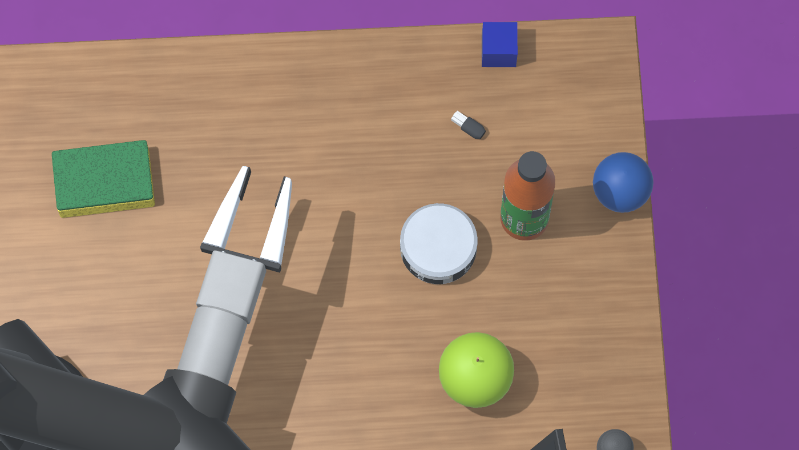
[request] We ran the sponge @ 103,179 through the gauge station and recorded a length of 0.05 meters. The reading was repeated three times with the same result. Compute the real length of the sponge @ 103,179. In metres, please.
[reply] 0.05
